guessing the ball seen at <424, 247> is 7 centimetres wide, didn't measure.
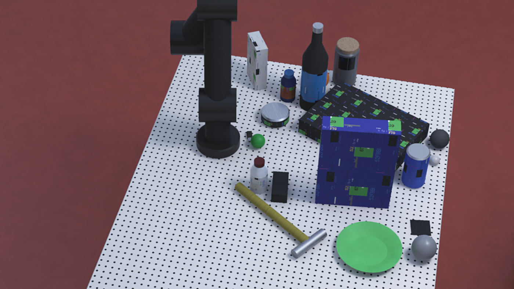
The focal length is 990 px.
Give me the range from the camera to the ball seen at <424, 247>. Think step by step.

Real span ≈ 6.5 cm
Endpoints: (411, 247), (436, 247)
Span in the image = 436 − 411 = 25 px
Distance from the camera = focal length × real span / span in the image = 990 × 6.5 / 25 = 257.4 cm
